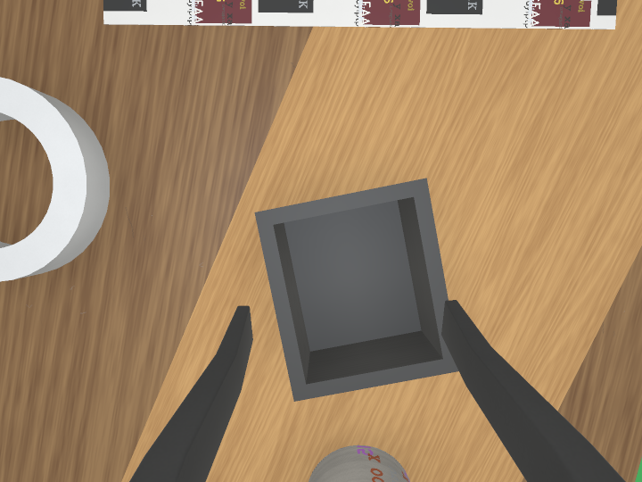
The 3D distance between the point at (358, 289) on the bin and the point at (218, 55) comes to 16 cm.
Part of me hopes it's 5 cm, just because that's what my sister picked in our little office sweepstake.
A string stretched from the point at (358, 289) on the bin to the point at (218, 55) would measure 16 cm.
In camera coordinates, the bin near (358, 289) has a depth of 25 cm.
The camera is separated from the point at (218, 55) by 24 cm.
